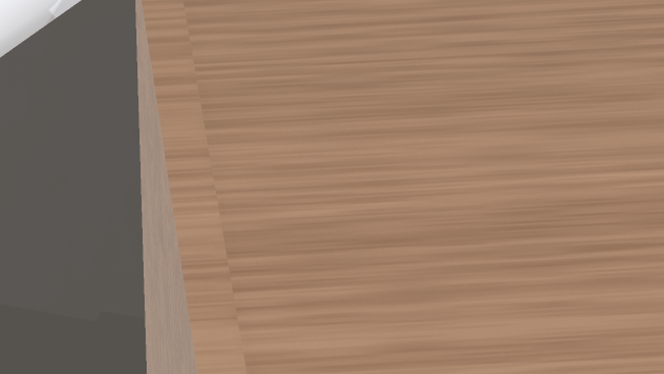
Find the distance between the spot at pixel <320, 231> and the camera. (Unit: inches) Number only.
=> 35.1
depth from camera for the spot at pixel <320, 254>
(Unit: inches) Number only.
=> 34.7
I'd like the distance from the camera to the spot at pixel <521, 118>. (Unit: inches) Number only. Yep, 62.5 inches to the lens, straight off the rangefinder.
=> 62.5
